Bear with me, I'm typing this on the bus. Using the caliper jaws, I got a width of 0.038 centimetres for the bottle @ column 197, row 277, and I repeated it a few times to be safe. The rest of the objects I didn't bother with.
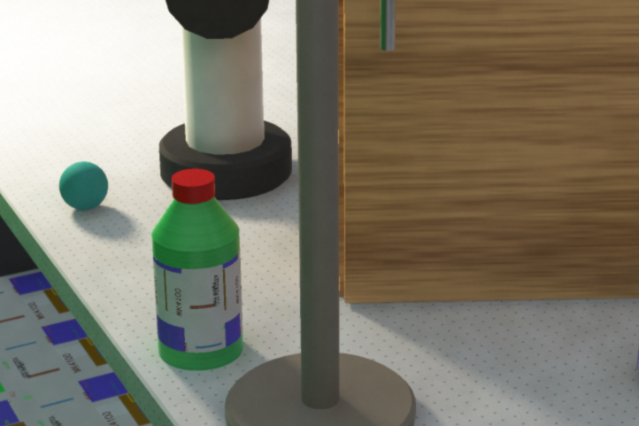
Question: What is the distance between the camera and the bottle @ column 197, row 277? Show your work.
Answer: 0.038 centimetres can't be right, so I'll go by the picture.
Real size ~ 6.1 cm
Edge pixels: (153, 271), (240, 268)
Size in pixels = sqrt((240 - 153)**2 + (271 - 268)**2) = 87 px
Focal length ~ 1510 px
Depth = focal length * real size / size in pixels = 1510 * 6.1 / 87 = 105.9 cm
